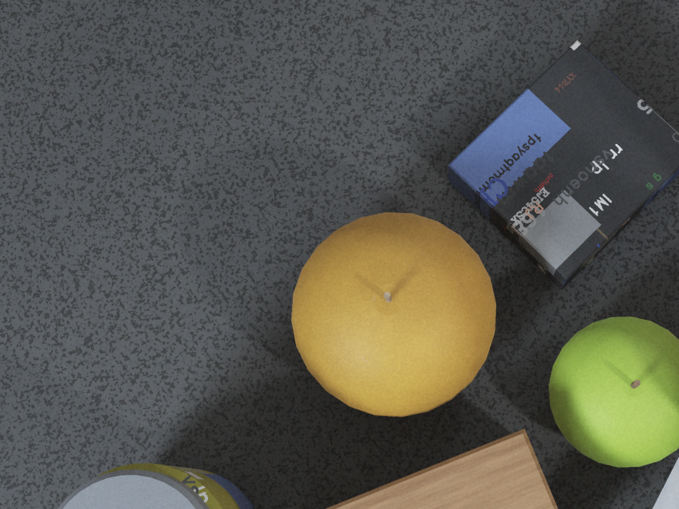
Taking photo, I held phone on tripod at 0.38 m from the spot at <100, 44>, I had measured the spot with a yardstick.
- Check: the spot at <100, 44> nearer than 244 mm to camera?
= no
